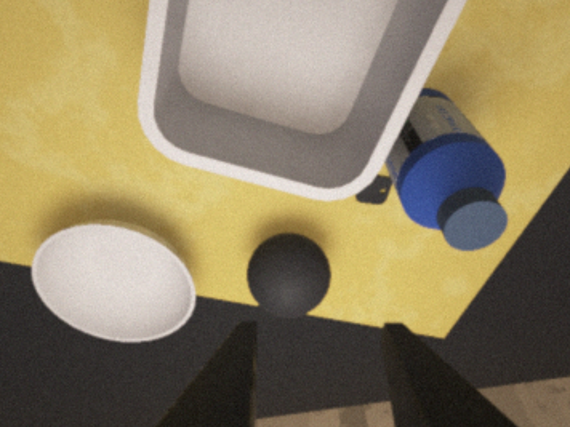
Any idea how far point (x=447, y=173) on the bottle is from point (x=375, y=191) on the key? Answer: approximately 114 mm
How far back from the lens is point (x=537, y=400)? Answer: approximately 545 mm
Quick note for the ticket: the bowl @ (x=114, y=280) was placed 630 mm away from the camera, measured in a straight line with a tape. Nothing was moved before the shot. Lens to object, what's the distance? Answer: 630 mm
